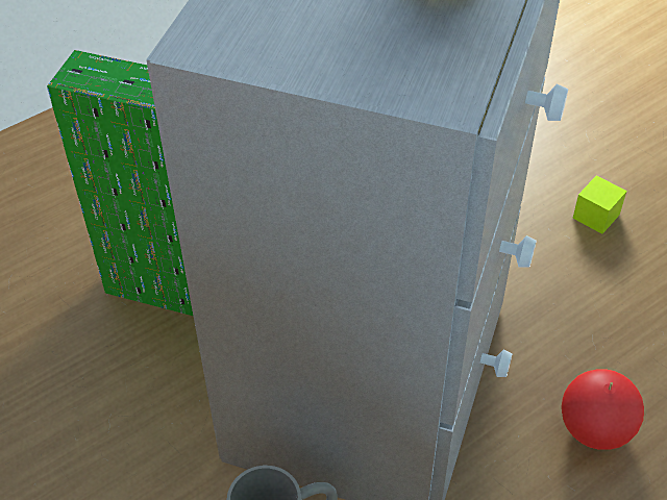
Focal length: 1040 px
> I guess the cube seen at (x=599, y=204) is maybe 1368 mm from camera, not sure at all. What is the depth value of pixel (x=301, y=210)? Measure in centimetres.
About 71.8 centimetres.
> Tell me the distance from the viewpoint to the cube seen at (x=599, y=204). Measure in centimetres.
About 121.9 centimetres.
